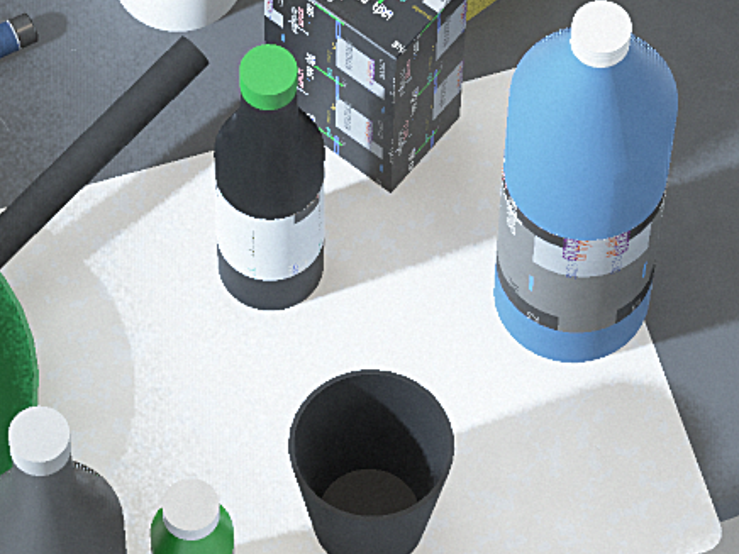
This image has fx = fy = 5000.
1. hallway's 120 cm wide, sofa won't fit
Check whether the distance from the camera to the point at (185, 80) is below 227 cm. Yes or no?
No.
